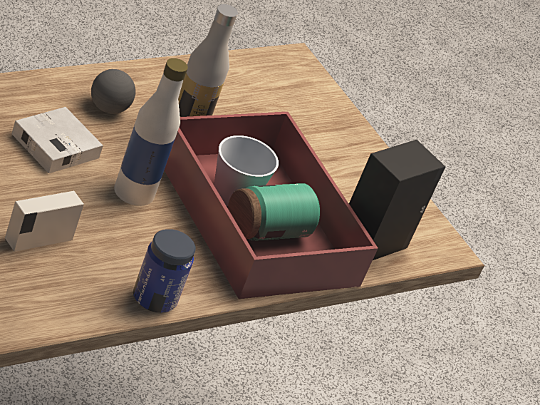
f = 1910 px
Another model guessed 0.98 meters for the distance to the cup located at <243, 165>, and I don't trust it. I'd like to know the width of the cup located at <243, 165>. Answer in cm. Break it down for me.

Distance from the camera ~ 276.3 cm
Edges: (214, 178), (269, 148)
Span in the image = sqrt((269 - 214)**2 + (178 - 148)**2) = 63 px
True span = distance from the camera * span in the image / focal length = 276.3 * 63 / 1910 = 9.1 cm
